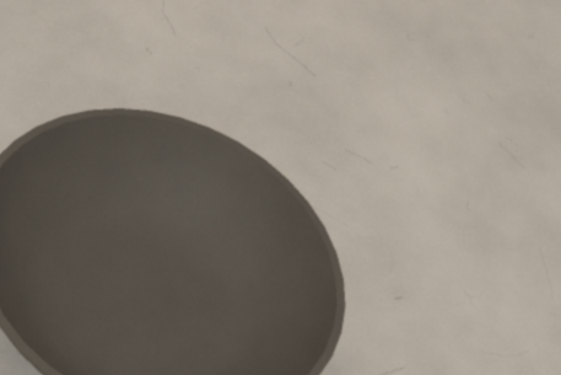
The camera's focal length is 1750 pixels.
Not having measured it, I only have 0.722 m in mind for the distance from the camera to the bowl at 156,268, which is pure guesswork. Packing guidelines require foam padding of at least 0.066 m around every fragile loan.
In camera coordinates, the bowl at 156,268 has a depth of 0.601 m.
